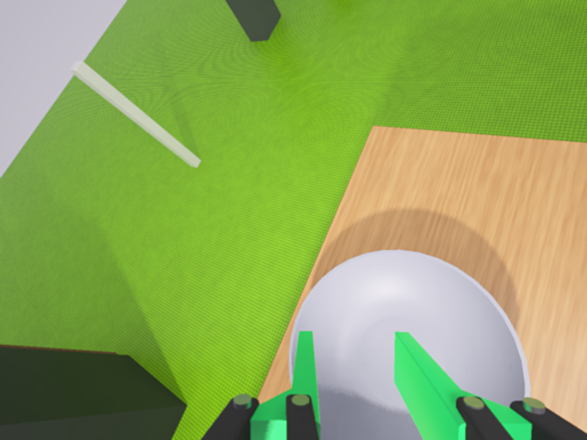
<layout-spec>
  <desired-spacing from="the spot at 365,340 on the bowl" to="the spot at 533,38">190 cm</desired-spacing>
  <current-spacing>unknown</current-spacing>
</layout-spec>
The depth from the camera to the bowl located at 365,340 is 32 cm.
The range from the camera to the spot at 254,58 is 221.3 cm.
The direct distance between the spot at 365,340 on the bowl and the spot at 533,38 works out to 168.3 cm.
